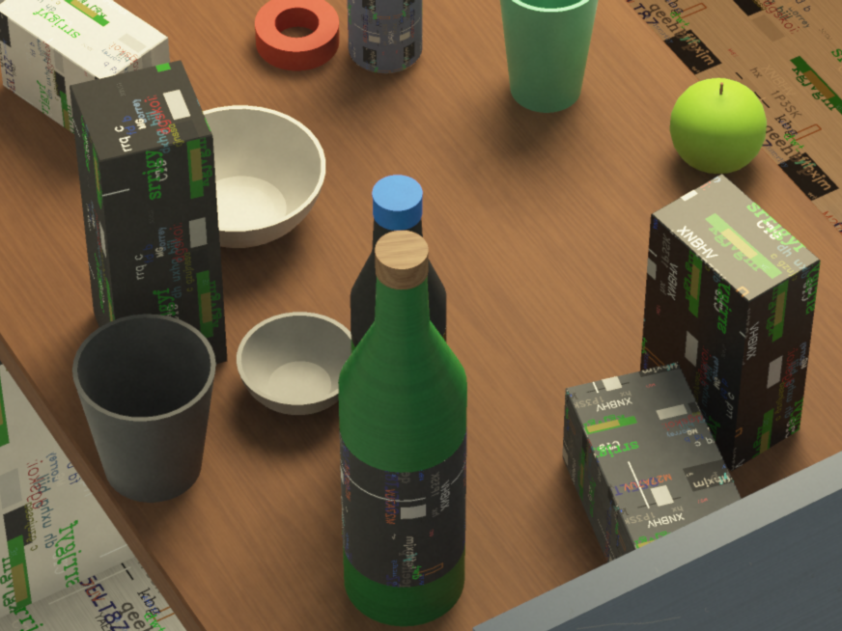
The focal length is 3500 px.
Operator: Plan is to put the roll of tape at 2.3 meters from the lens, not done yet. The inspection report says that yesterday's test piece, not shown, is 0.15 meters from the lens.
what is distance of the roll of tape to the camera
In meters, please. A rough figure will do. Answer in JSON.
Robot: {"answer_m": 2.5}
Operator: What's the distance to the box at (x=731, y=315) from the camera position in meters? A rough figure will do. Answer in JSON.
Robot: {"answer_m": 2.2}
